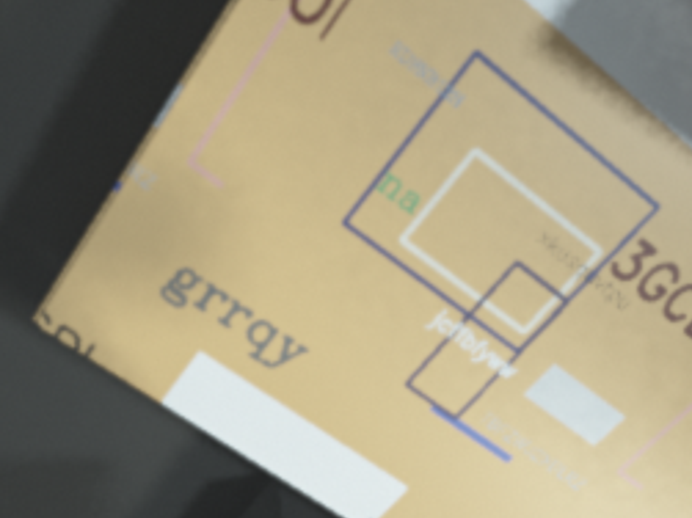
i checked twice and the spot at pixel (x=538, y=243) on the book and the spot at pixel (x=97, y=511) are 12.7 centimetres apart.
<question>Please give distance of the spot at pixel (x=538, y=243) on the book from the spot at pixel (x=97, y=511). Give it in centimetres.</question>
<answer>I get 12.7 centimetres.</answer>
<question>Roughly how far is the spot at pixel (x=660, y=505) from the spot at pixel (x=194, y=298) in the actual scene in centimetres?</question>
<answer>I get 10.3 centimetres.</answer>
